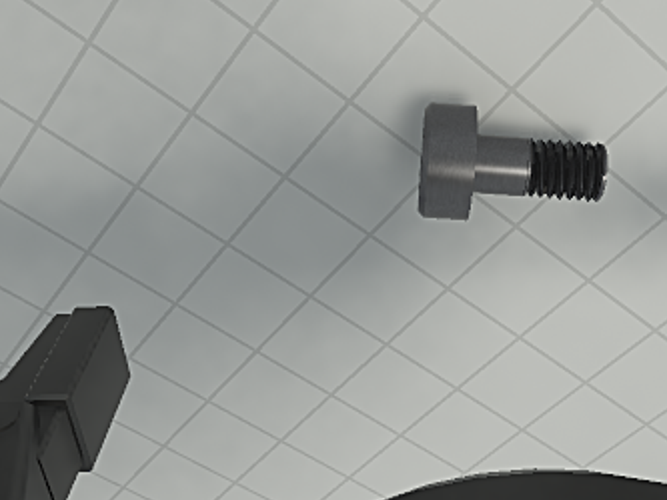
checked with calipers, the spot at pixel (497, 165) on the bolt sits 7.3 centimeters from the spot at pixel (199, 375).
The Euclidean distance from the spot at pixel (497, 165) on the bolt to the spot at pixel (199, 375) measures 7.3 centimeters.
